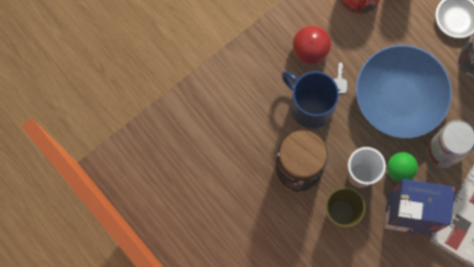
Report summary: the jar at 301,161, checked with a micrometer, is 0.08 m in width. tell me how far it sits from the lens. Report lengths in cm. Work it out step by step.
True size = 8.0 cm (as stated)
Edges: (277, 158), (326, 164)
Apparent size = sqrt((326 - 277)^2 + (164 - 158)^2) = 49 px
Focal length ≈ 860 px
Distance = focal length * true size / apparent size = 860 * 8.0 / 49 = 140.4 cm
